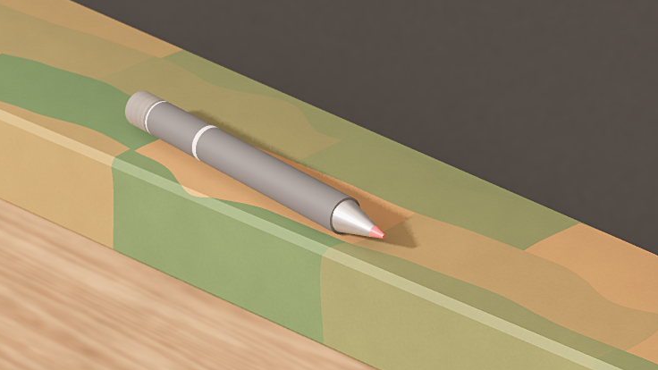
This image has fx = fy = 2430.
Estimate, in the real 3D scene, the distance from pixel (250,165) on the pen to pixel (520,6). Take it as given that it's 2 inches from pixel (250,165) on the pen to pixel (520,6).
2 inches
